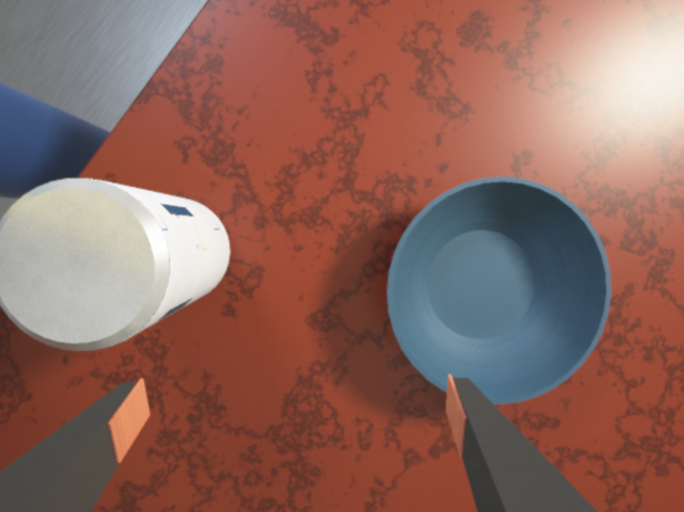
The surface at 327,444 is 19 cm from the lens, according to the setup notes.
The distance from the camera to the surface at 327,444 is 19 cm.
